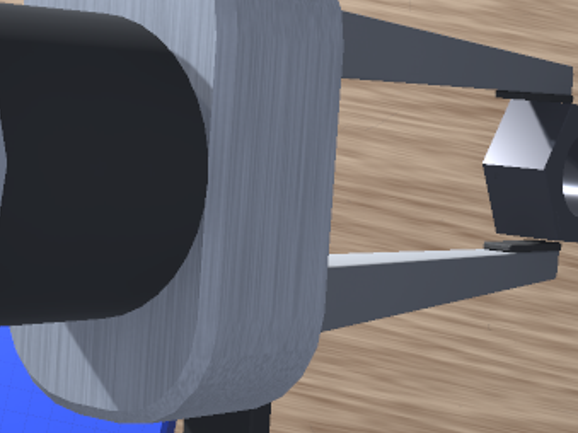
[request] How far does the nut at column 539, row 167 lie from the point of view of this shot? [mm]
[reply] About 438 millimetres.
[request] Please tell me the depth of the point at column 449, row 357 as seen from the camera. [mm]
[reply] About 1359 millimetres.
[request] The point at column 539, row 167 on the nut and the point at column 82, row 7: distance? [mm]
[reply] About 136 millimetres.
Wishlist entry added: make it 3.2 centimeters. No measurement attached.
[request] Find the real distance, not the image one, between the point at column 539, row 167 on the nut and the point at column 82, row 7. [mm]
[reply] About 136 millimetres.
